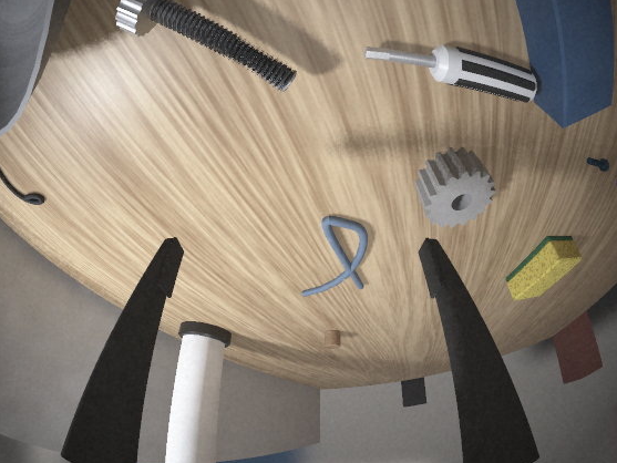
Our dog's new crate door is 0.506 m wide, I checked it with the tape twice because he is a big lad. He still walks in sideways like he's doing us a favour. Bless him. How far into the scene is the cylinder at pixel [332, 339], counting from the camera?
About 0.381 m
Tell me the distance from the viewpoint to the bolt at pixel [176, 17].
About 0.072 m
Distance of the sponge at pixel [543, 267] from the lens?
About 0.218 m
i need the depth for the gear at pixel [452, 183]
About 0.135 m
